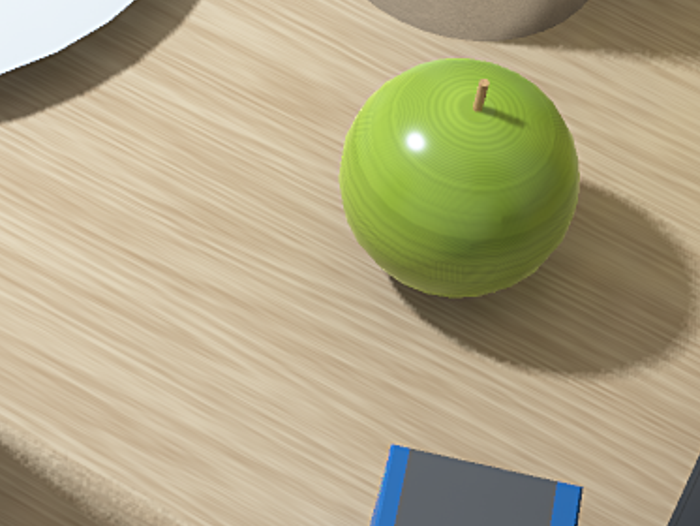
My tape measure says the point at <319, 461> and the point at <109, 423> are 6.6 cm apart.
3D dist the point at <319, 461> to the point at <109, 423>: 6.6 cm
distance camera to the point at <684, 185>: 85.4 cm
